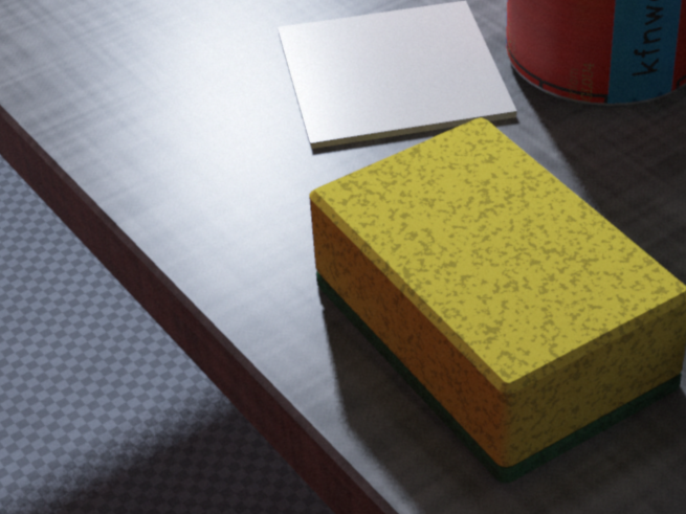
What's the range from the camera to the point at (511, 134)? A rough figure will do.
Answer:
53 cm, roughly.
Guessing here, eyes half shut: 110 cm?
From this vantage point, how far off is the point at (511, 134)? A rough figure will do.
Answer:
53 cm from the camera.
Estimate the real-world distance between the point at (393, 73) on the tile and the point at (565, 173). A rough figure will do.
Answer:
About 8 cm apart.
